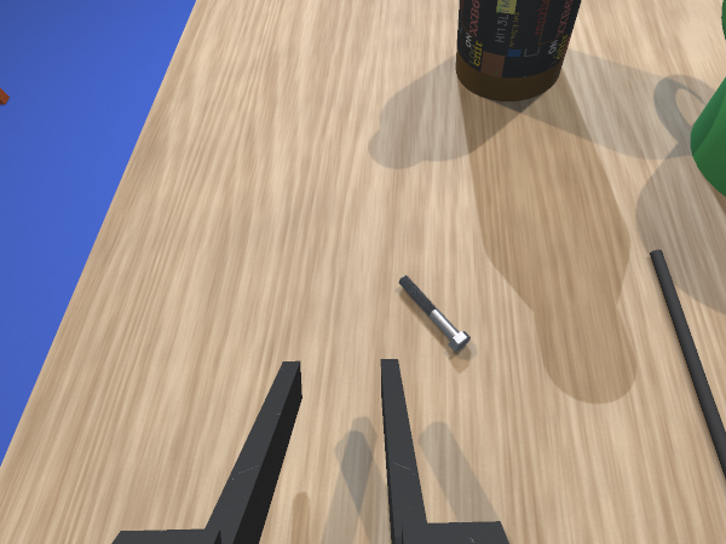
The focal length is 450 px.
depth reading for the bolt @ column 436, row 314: 7.2 inches
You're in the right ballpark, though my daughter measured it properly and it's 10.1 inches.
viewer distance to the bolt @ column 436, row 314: 10.1 inches
